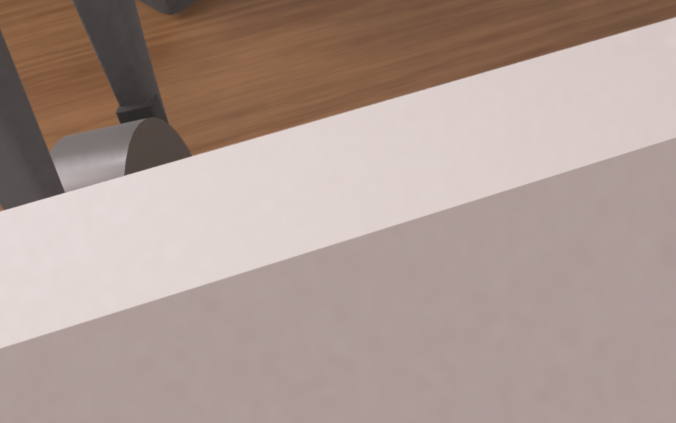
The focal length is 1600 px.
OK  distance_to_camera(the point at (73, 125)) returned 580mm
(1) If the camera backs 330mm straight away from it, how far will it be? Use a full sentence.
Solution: Going by the figure you gave, it's 910mm.
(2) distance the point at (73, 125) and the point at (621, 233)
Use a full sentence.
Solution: A string stretched from the point at (73, 125) to the point at (621, 233) would measure 428mm.
